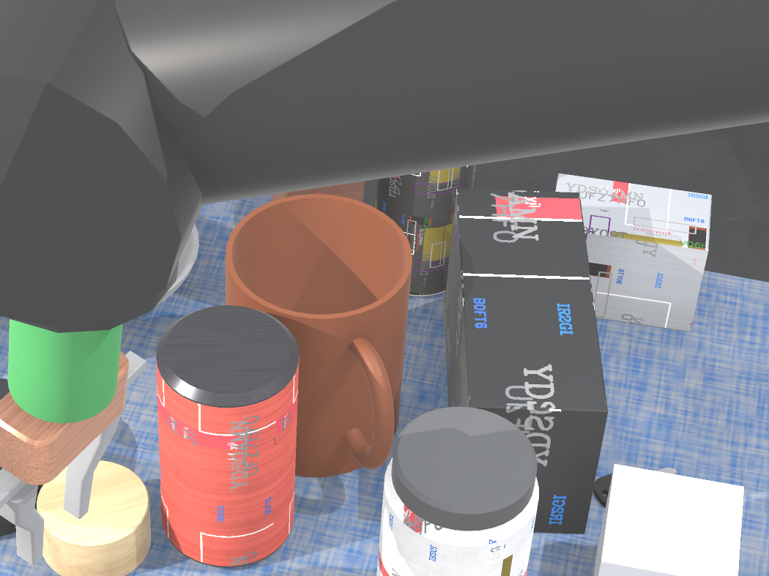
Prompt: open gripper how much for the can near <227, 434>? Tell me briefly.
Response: Width-wise, the can near <227, 434> comes in at 6.4 centimetres.

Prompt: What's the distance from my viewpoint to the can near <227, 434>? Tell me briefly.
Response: Measured from the camera, the can near <227, 434> is 88.8 centimetres away.

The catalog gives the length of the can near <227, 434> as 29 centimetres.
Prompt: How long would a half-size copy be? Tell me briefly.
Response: That comes to 14.5 centimetres.

